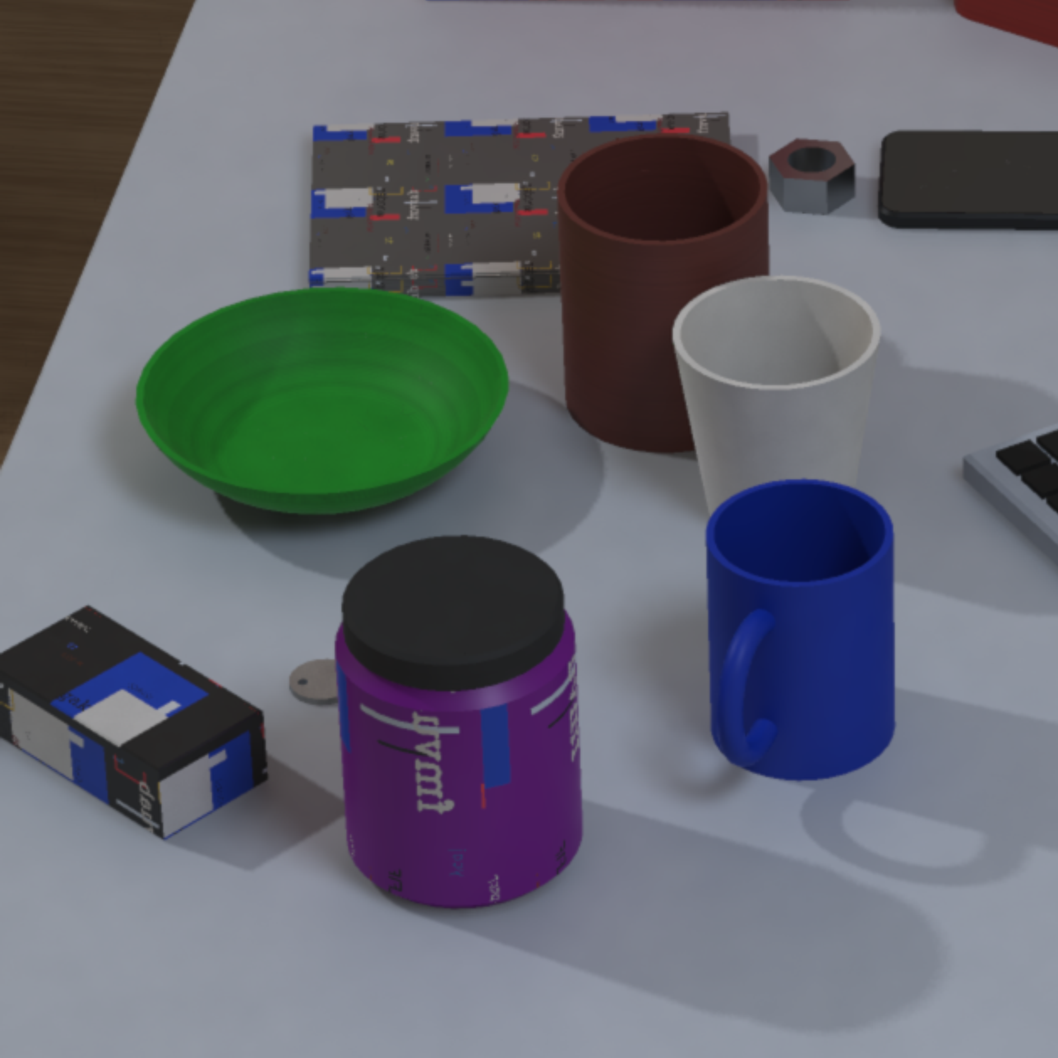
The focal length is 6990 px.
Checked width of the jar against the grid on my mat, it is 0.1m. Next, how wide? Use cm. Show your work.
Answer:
Real span = 10.0 cm (from the question)
So the width is 10.0 cm.
